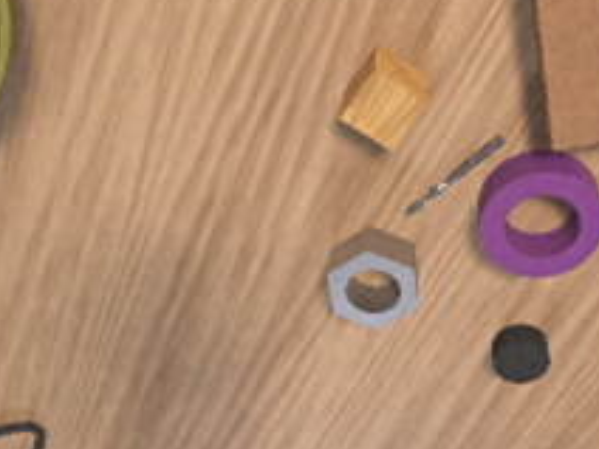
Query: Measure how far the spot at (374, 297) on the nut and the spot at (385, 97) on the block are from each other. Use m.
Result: 0.109
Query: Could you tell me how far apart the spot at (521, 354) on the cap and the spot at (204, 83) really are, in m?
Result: 0.19
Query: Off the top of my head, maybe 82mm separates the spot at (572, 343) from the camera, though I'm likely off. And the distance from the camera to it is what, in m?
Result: 0.417
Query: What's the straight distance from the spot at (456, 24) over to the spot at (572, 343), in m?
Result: 0.174
